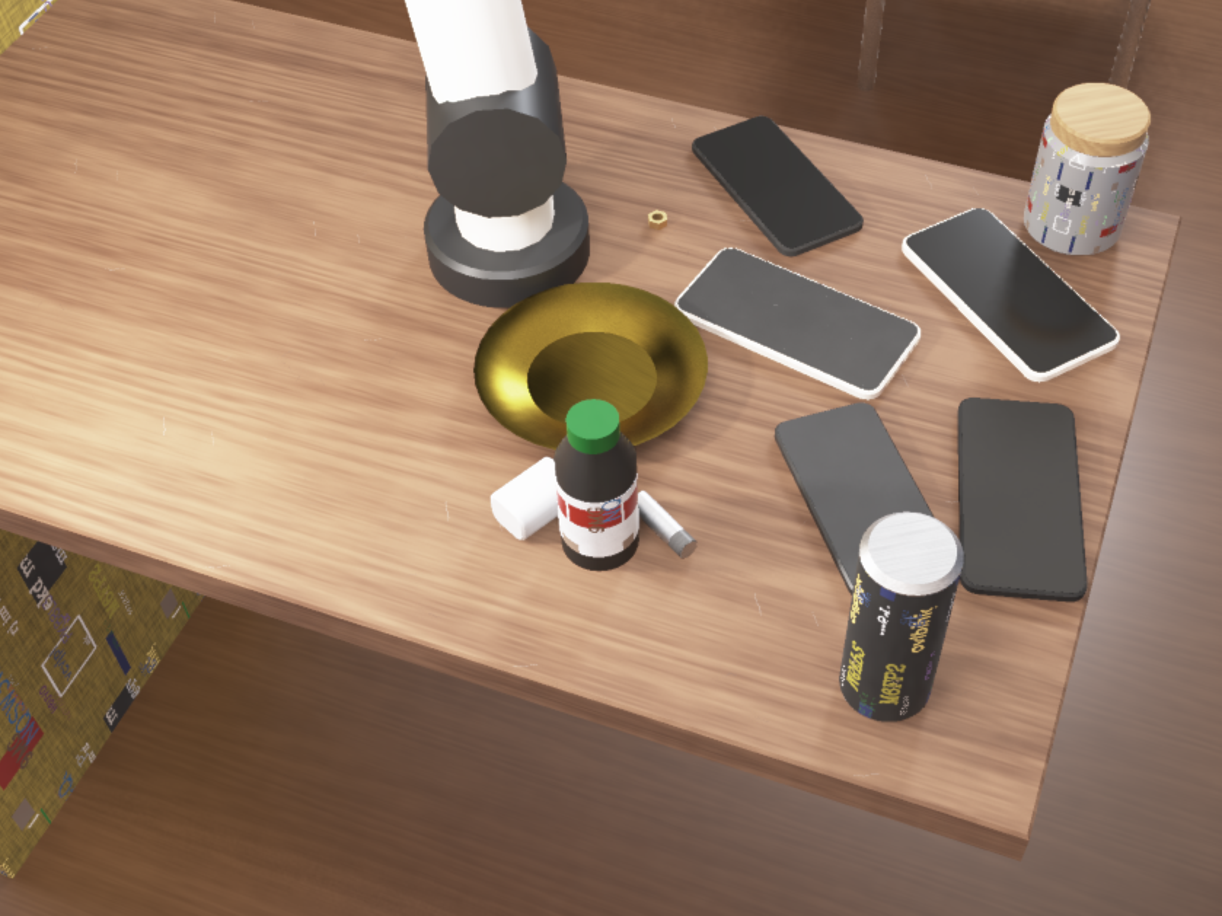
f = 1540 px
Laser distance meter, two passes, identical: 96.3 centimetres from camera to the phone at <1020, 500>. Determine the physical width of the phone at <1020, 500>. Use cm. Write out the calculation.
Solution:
Distance from the camera = 96.3 cm, as given
Endpoints: (958, 500), (1079, 498)
Size in the image = √((1079 - 958)² + (500 - 498)²) = 121 px
Actual size = distance from the camera × size in the image / focal length = 96.3 × 121 / 1540 = 7.6 cm
